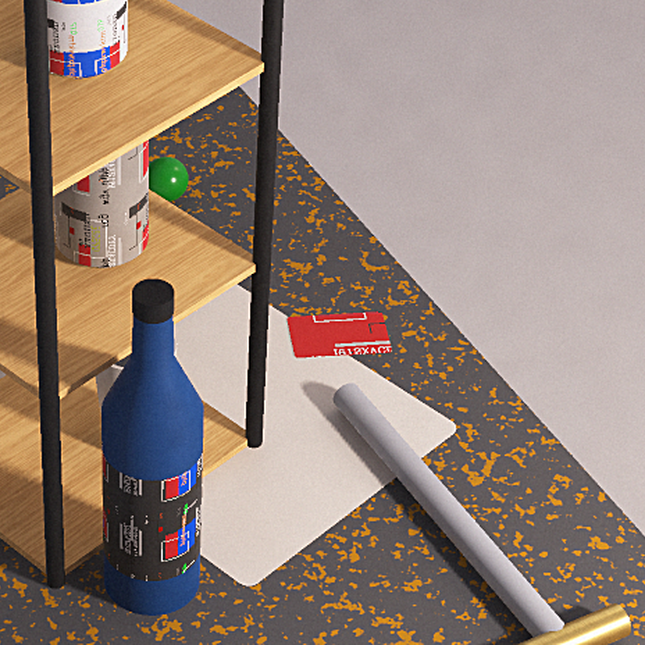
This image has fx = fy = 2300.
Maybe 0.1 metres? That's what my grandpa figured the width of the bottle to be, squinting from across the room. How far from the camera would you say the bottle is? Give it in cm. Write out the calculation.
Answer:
Real span ~ 7.4 cm
Opposite edges: (102, 446), (202, 446)
Span in pixels = 202 - 102 = 100 px
Distance = focal length * real span / span in pixels = 2300 * 7.4 / 100 = 170.2 cm
